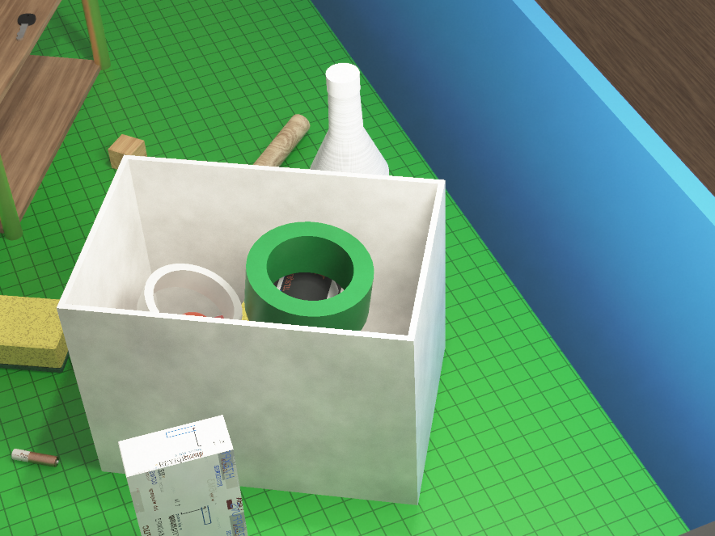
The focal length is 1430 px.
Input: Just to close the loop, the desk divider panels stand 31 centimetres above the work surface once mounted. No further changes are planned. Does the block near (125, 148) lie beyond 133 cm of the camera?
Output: Yes
